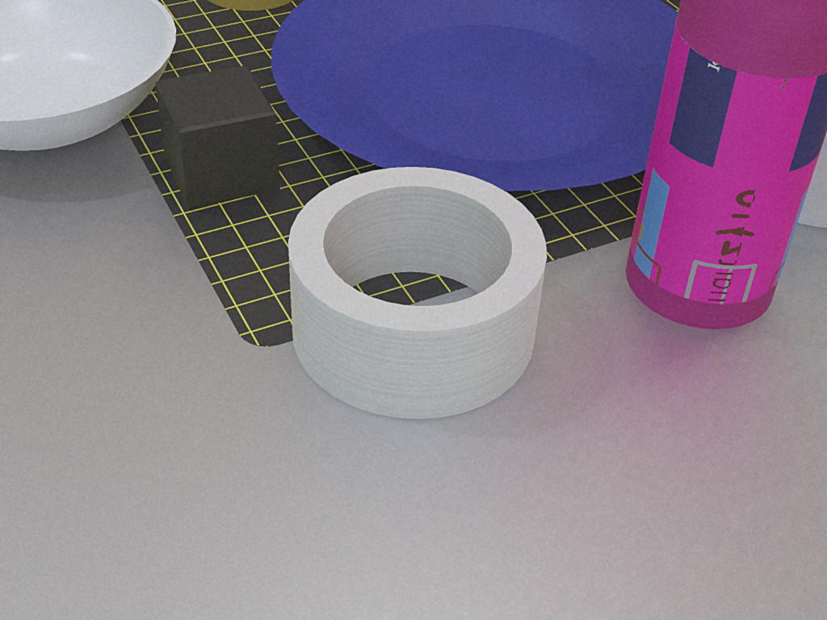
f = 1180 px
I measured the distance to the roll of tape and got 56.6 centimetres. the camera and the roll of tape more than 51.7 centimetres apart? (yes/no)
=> yes
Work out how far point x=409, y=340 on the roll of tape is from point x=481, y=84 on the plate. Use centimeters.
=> I get 32.2 centimetres.
